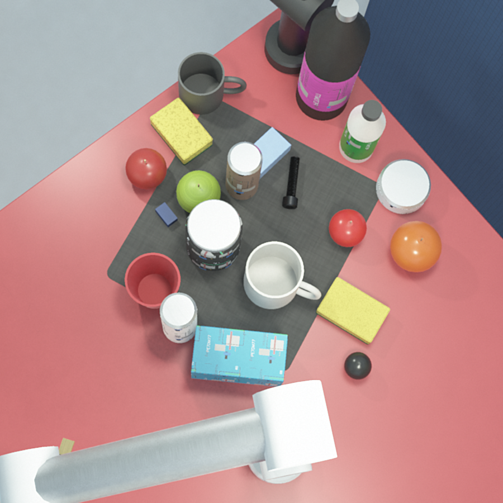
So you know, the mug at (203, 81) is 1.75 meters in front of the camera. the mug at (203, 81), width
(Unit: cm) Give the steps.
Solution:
Depth ≈ 175.0 cm, as given
Edge pixels: (179, 98), (224, 67)
Size in pixels = √((224 − 179)² + (98 − 67)²) = 55 px
Focal length ≈ 1030 px
Real size = depth × size in pixels / focal length = 175.0 × 55 / 1030 = 9.3 cm
